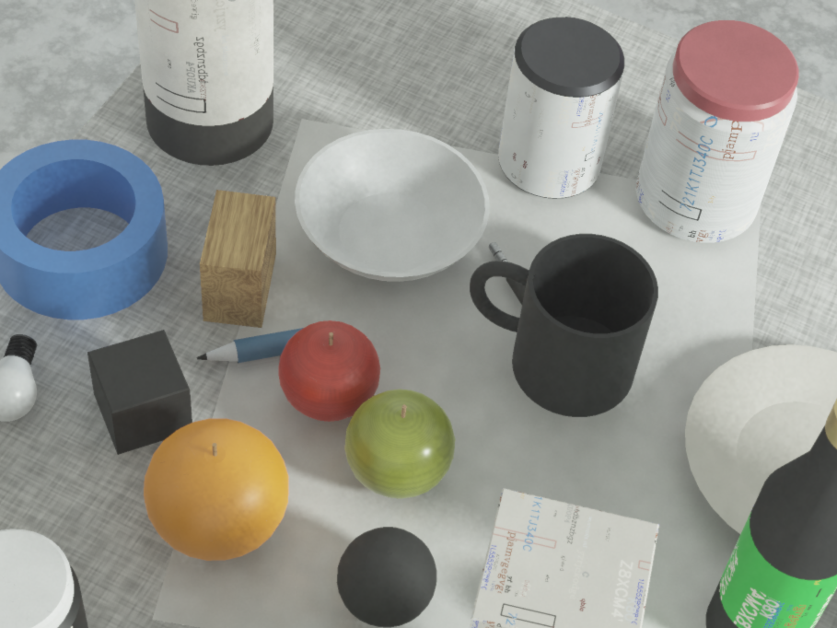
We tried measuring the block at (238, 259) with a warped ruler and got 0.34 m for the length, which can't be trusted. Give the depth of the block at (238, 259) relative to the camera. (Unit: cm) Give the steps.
Actual size ≈ 8.3 cm
Edges: (229, 323), (246, 193)
Size in the image = √((246 − 229)² + (323 − 193)²) = 131 px
Focal length ≈ 1660 px
Depth = focal length × actual size / size in the image = 1660 × 8.3 / 131 = 105.2 cm
